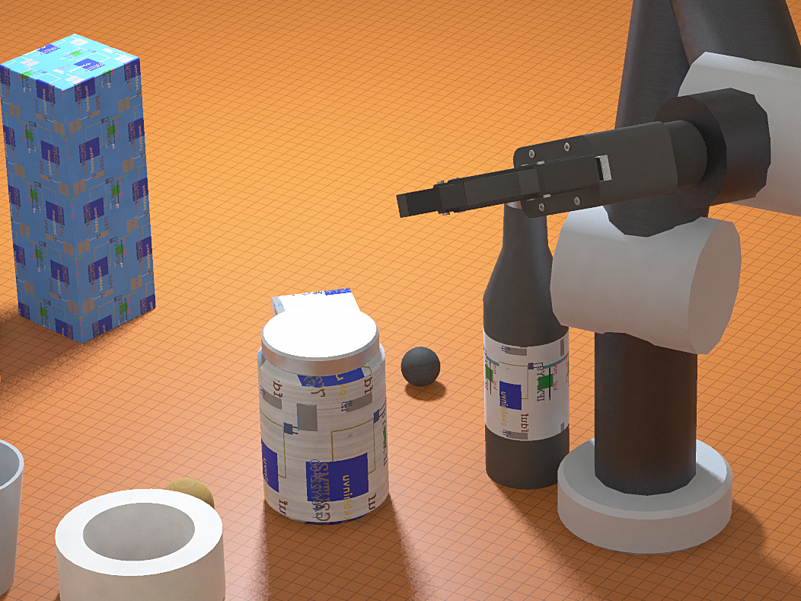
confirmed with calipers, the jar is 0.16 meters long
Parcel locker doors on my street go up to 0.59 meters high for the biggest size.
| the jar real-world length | 0.16 meters. |
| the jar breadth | 0.09 meters. |
